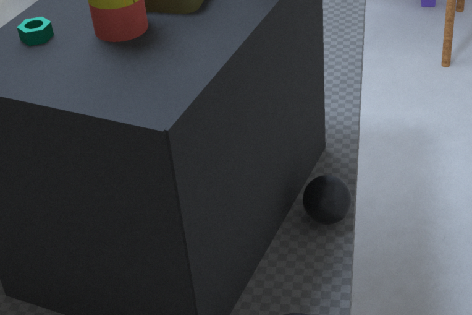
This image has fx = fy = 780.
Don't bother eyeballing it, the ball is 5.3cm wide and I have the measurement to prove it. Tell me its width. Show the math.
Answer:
Physical span = 5.3 cm (your figure)
There's nothing to calculate: the width is 5.3 cm.
